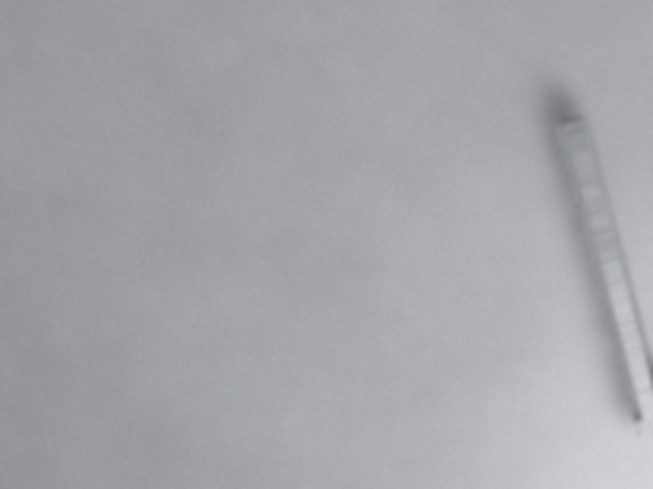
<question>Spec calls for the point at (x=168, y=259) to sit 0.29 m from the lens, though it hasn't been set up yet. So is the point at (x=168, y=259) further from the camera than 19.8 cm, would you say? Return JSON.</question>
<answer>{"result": true}</answer>
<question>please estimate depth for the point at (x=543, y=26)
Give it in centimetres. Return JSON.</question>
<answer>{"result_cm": 24}</answer>
